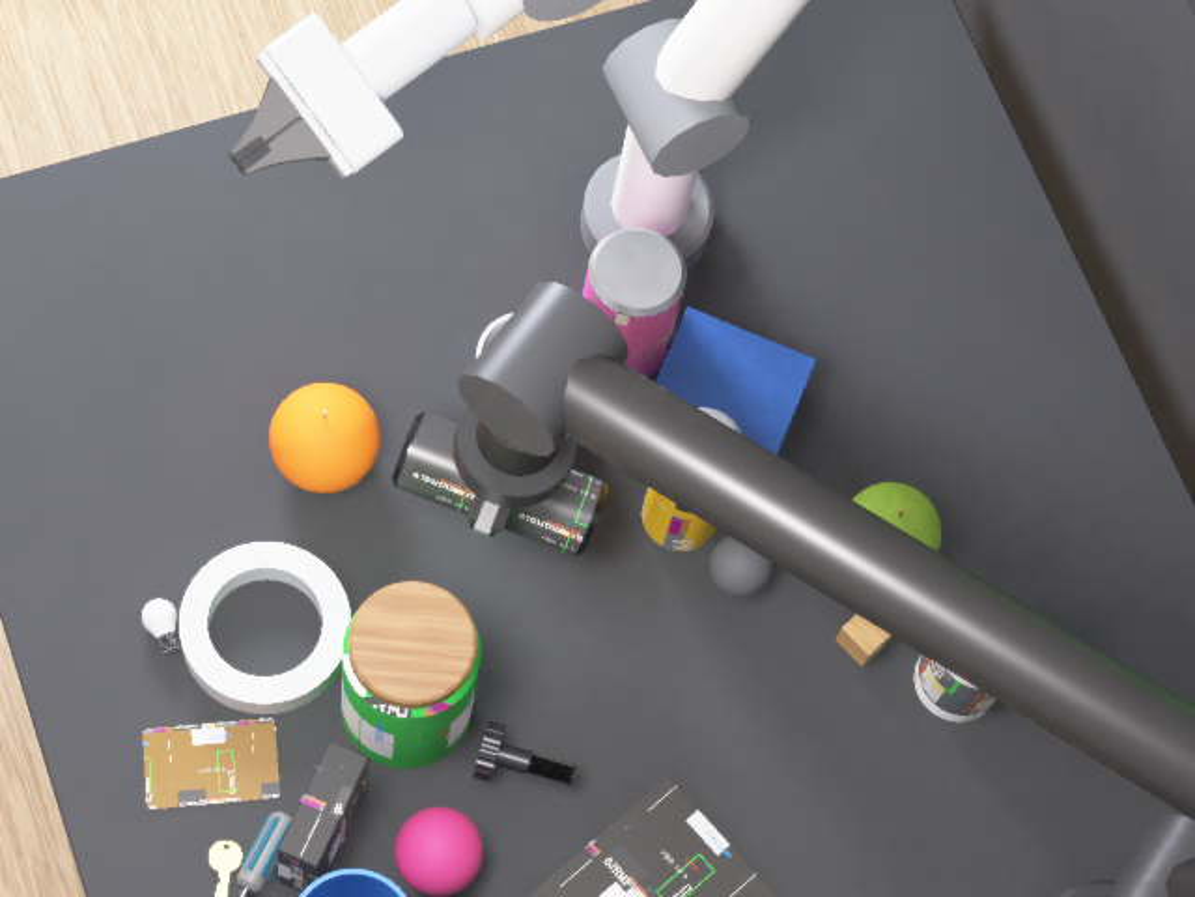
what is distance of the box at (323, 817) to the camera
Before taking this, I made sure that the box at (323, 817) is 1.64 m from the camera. 1.64 m
